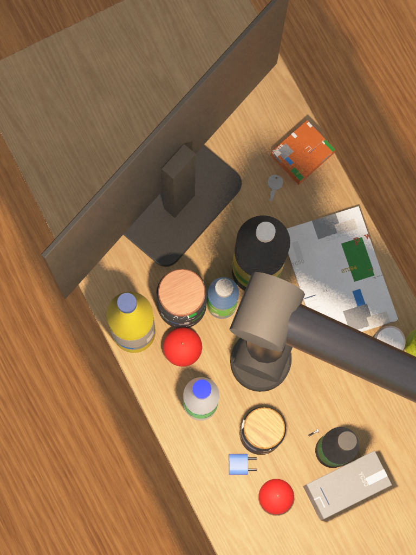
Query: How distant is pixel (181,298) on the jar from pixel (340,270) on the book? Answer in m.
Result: 0.31
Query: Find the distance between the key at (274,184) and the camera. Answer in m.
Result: 2.51
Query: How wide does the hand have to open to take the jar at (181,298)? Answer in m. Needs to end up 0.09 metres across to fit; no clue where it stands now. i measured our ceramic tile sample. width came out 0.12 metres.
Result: 0.08
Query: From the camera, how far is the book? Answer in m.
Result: 2.47
